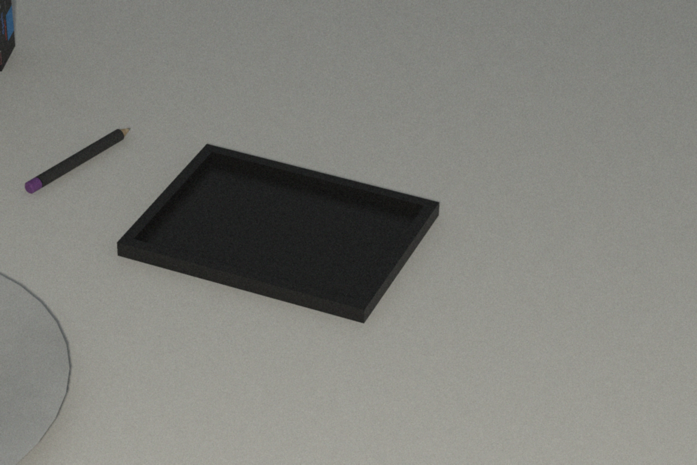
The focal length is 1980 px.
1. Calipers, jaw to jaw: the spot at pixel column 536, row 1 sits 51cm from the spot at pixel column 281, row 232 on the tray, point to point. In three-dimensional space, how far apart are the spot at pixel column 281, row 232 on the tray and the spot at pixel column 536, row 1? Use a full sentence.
The Euclidean distance from the spot at pixel column 281, row 232 on the tray to the spot at pixel column 536, row 1 measures 51cm.
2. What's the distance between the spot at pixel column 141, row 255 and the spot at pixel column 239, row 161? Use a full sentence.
In the real scene, the spot at pixel column 141, row 255 and the spot at pixel column 239, row 161 are separated by 16cm, point to point.
